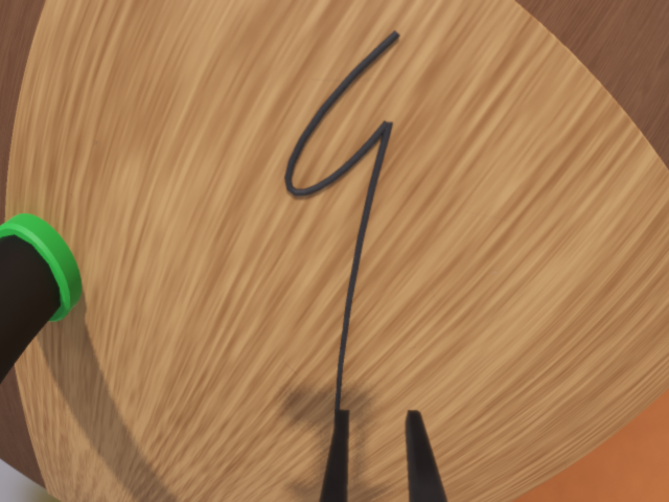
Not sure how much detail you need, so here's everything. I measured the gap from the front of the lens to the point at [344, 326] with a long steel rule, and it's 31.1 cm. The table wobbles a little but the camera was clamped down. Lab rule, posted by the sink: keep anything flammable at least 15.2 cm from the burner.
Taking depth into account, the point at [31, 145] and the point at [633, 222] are 52.4 cm apart.
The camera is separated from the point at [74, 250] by 29.8 cm.
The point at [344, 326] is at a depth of 31.1 cm.
